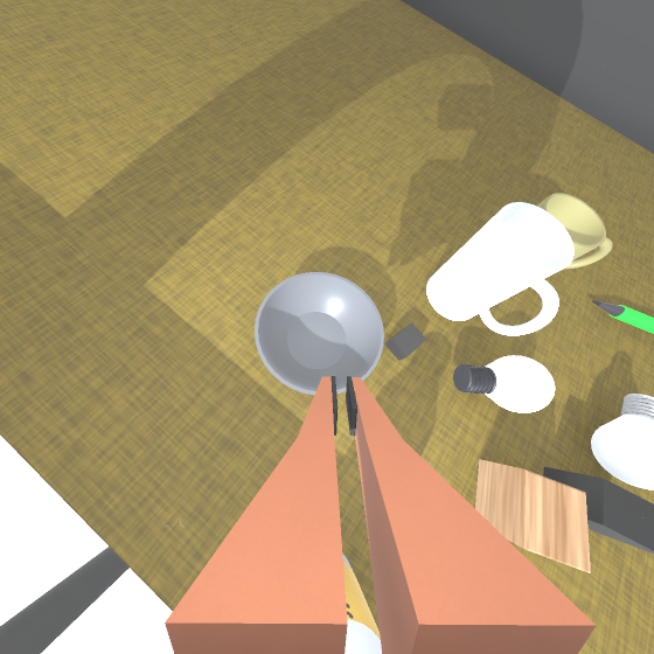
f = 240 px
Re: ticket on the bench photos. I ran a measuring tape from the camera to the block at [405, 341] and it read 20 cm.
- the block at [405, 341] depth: 20 cm
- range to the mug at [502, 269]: 16.3 cm
